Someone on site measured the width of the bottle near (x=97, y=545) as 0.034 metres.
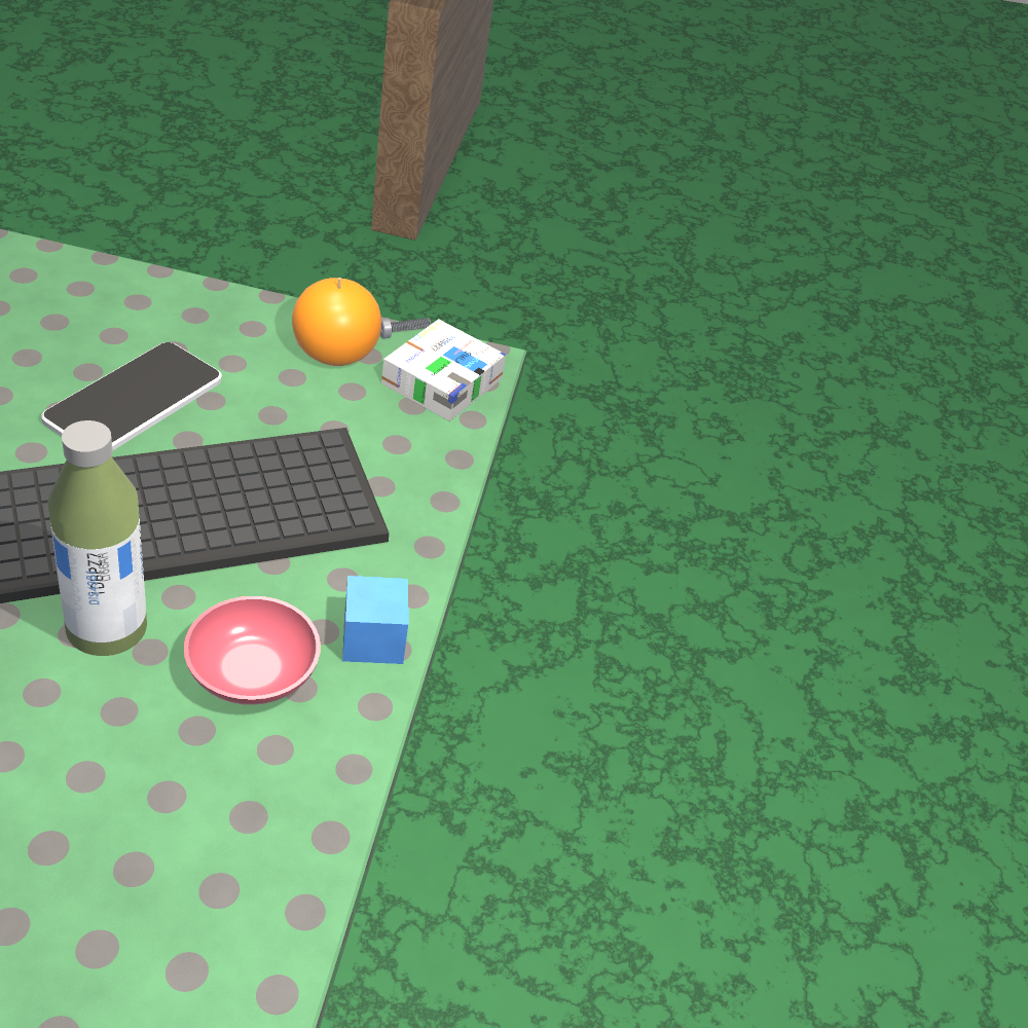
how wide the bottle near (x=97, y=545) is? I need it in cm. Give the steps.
Physical size ≈ 3.4 cm (given)
Answer: 3.4 cm
